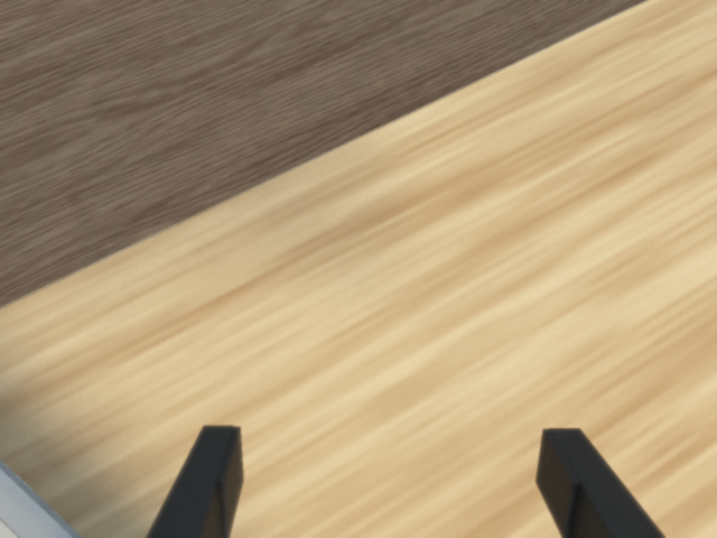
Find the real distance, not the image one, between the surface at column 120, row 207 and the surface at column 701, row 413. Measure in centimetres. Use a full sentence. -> Going straight from the surface at column 120, row 207 to the surface at column 701, row 413 covers 88.5 cm.
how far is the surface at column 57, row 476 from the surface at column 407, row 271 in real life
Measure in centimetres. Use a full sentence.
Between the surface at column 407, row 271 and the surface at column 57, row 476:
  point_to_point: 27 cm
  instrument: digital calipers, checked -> The segment joining the surface at column 407, row 271 and the surface at column 57, row 476 has a length of 27 cm.
